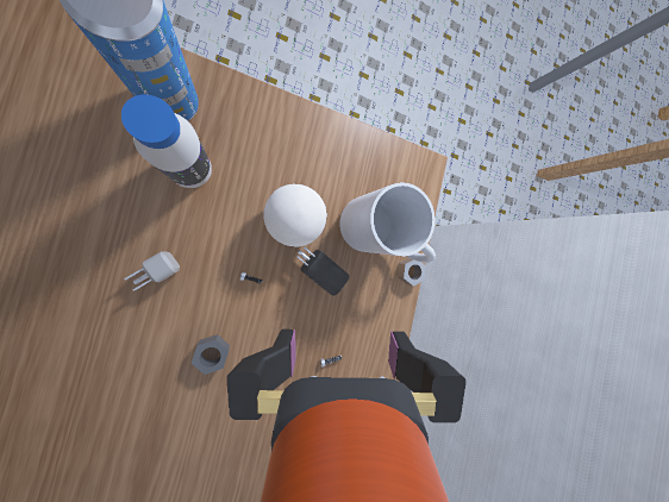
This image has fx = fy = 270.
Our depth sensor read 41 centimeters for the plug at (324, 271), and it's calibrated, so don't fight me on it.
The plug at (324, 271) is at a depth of 41 centimeters.
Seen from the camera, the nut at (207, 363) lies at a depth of 39.9 centimeters.
